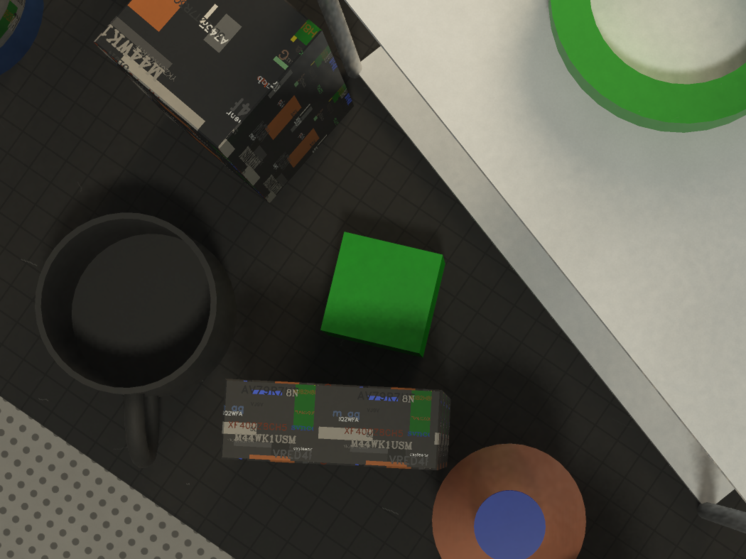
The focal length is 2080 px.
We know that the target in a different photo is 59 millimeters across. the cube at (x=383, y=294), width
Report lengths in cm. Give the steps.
Depth ≈ 104.9 cm
Endpoints: (331, 282), (434, 306)
Size in pixels = √((434 − 331)² + (306 − 282)²) = 106 px
Real size = depth × size in pixels ÷ focal length = 104.9 × 106 ÷ 2080 = 5.3 cm
